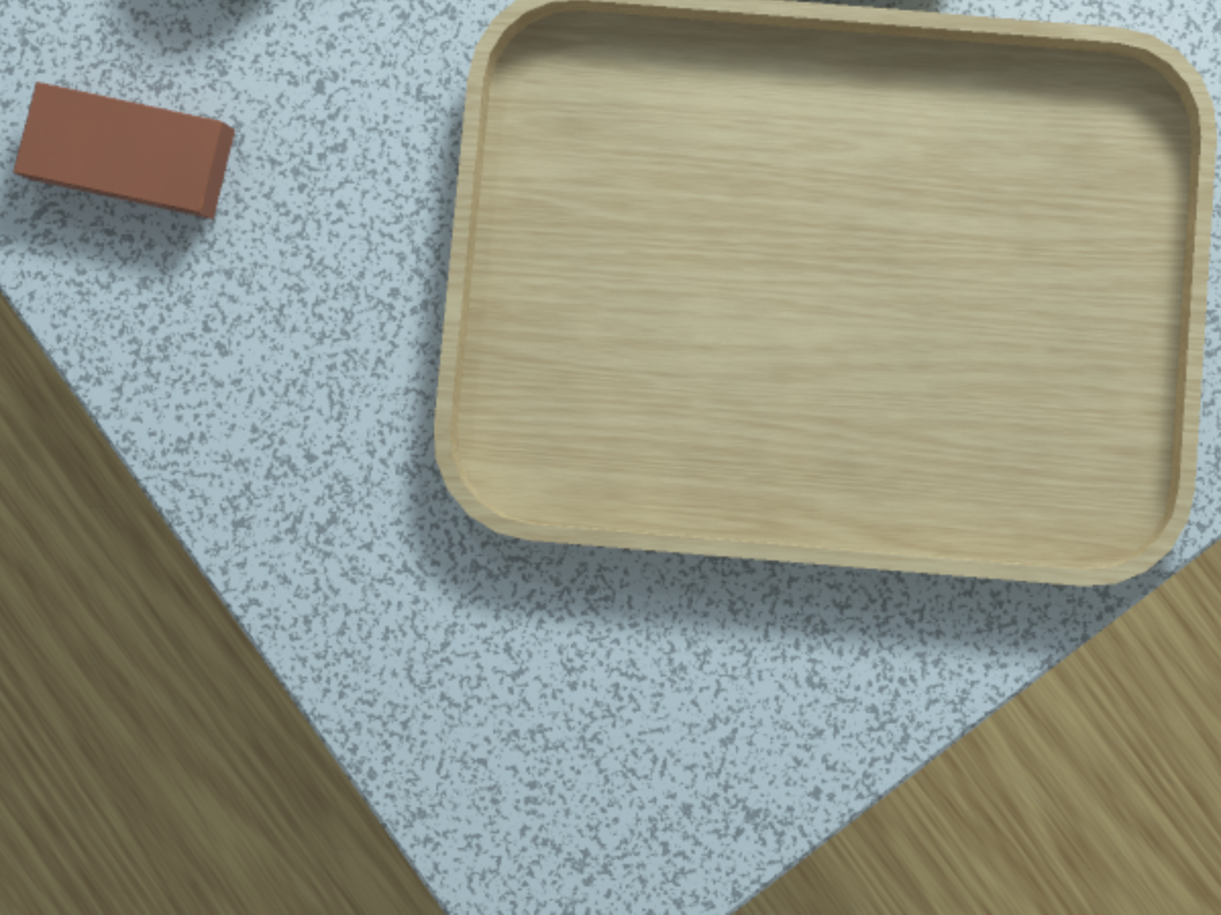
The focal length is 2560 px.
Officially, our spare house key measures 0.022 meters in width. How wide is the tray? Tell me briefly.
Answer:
Just about 0.304 meters.
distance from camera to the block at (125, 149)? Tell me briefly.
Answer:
The depth is 1.032 meters.
